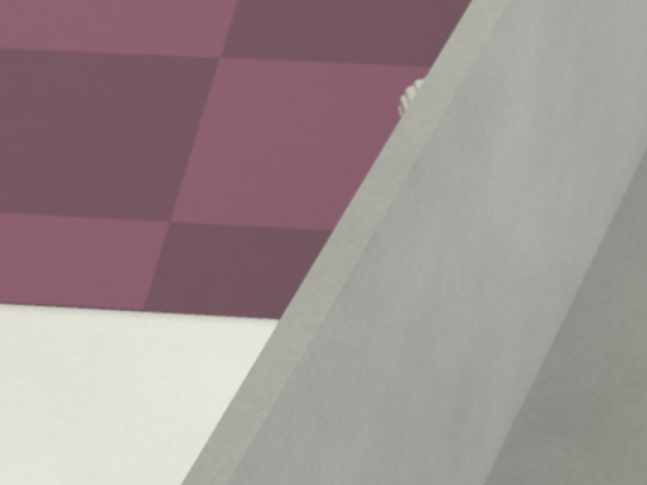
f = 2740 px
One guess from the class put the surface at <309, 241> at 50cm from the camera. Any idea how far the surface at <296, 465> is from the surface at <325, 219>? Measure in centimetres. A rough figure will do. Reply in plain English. Just about 13cm.
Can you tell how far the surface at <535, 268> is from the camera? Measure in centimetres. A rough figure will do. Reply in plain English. Around 38cm.
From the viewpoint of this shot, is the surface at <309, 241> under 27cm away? Nope
